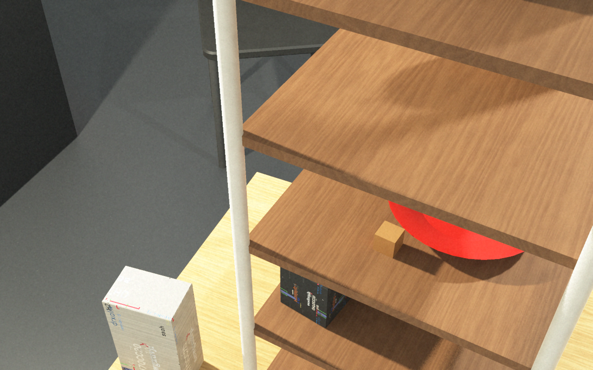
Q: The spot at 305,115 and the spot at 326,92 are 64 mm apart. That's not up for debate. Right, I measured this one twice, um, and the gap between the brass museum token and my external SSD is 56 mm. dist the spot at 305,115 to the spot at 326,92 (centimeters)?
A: 6.4 centimeters
